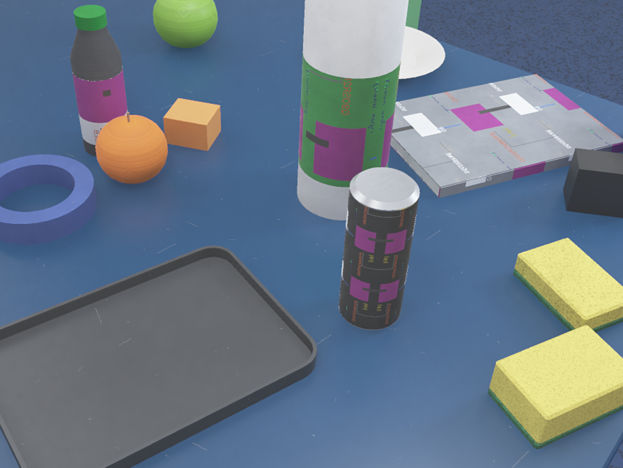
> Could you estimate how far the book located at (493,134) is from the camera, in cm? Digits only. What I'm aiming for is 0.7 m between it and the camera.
89.6
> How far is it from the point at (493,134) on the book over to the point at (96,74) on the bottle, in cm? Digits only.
42.9
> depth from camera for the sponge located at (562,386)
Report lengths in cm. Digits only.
58.9
